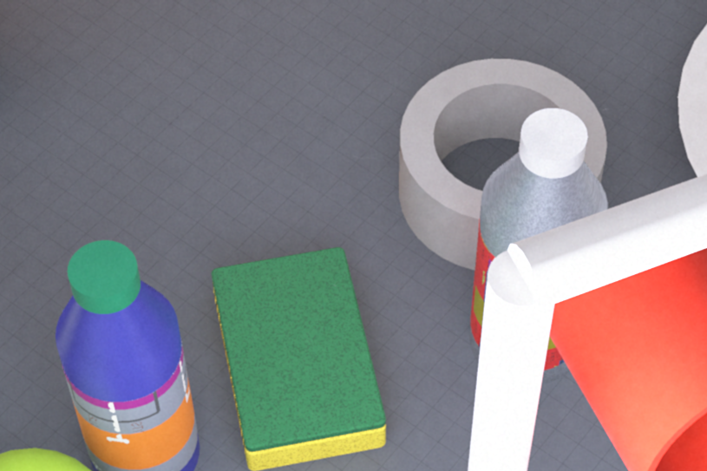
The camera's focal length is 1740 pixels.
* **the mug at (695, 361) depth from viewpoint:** 0.549 metres
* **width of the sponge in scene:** 0.072 metres
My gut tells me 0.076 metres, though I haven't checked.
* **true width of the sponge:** 0.072 metres
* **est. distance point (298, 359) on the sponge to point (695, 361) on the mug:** 0.375 metres
